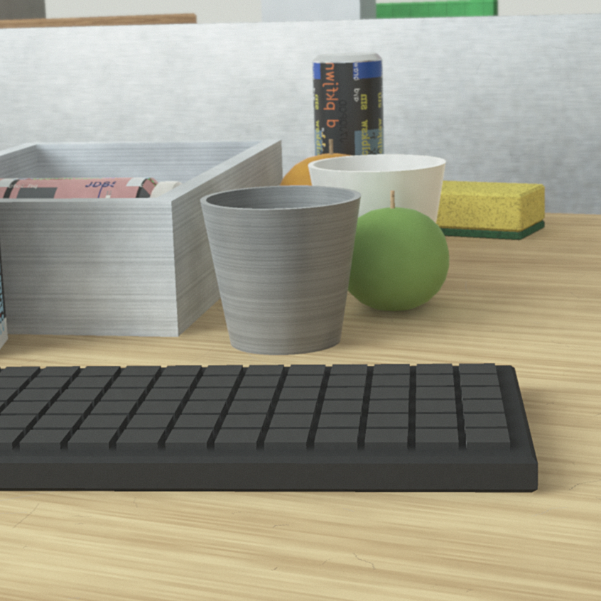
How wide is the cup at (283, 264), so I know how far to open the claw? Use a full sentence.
In reality, the cup at (283, 264) is 6.9 cm wide.
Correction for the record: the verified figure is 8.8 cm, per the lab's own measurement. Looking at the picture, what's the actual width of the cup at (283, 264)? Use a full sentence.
The true width of the cup at (283, 264) is 8.8 cm.
